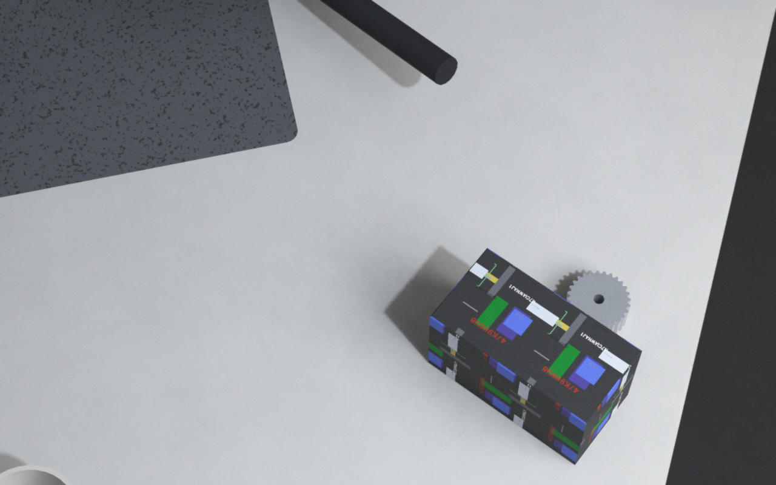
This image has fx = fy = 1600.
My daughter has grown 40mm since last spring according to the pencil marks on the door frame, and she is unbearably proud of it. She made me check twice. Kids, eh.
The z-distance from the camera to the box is 1008mm.
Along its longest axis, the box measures 134mm.
